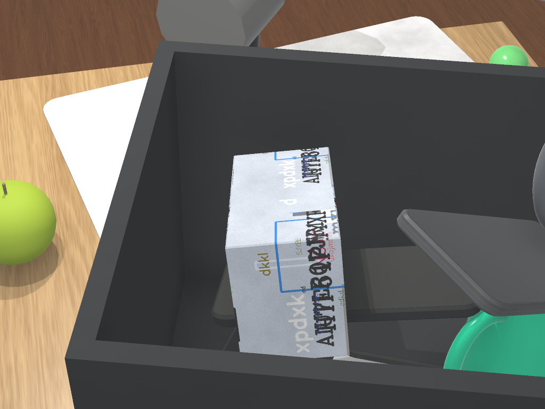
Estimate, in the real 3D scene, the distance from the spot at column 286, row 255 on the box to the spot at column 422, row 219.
I'd say 77 mm.
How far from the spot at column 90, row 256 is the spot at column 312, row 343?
Approximately 299 mm.
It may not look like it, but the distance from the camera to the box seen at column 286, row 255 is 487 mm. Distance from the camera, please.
487 mm from the camera.
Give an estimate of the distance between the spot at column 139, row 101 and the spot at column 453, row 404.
I get 556 mm.
